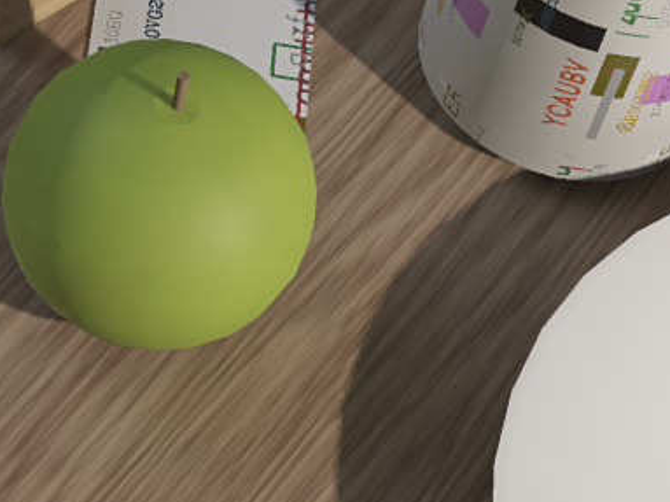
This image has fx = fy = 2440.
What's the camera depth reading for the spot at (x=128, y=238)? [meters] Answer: About 0.496 meters
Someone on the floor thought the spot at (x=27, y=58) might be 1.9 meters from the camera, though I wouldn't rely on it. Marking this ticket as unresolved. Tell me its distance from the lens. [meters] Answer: About 0.583 meters
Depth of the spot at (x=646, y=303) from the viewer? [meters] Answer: About 0.552 meters
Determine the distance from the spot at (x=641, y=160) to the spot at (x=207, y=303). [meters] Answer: About 0.129 meters
